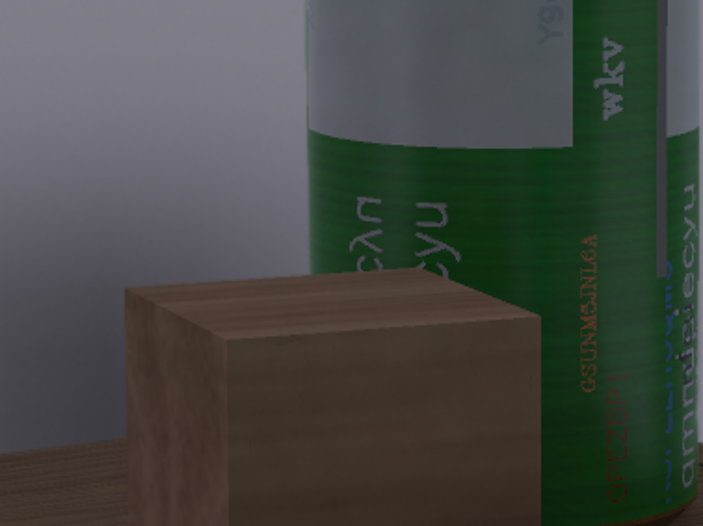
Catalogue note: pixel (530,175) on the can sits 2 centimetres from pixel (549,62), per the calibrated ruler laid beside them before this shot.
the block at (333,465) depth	61 centimetres
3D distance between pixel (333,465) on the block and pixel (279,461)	1 centimetre
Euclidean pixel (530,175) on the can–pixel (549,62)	2 centimetres
